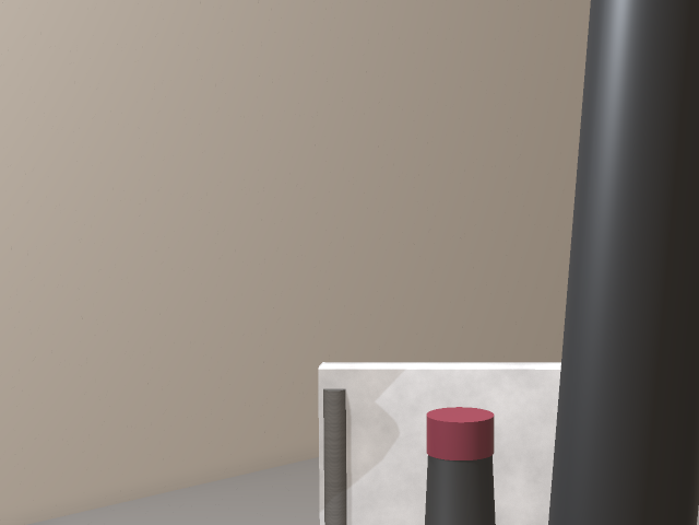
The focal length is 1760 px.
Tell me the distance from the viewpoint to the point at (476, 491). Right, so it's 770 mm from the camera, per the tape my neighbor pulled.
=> It's 770 mm away.
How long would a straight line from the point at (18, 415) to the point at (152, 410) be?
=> 417 mm
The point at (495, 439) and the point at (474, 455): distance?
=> 1417 mm
